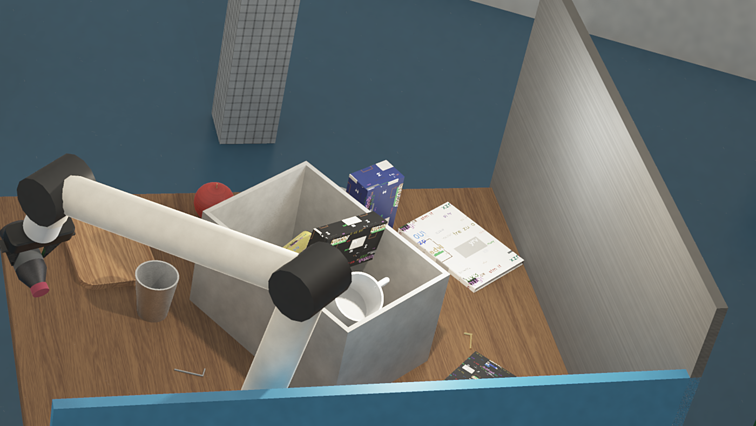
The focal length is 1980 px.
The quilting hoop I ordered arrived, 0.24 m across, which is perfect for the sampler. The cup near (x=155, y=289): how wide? 0.07 m
